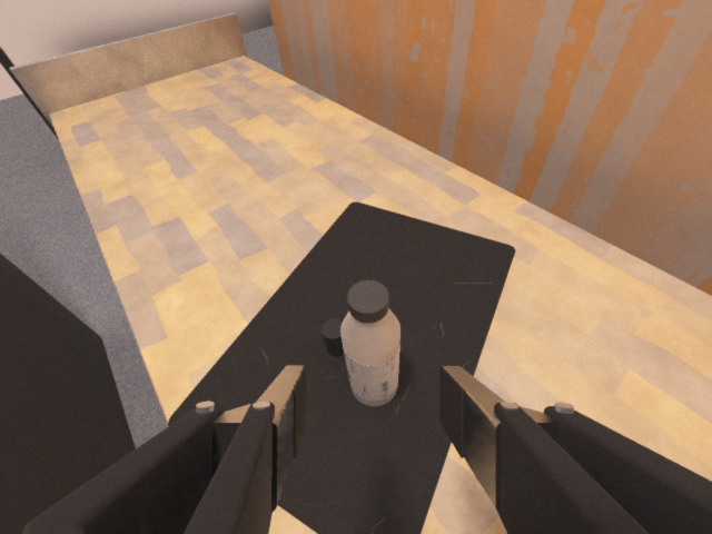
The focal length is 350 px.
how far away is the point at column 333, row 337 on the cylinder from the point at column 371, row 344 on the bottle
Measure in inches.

4 inches

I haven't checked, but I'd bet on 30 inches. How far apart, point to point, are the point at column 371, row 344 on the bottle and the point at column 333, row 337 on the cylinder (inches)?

4 inches

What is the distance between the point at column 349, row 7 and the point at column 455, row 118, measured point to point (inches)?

15 inches

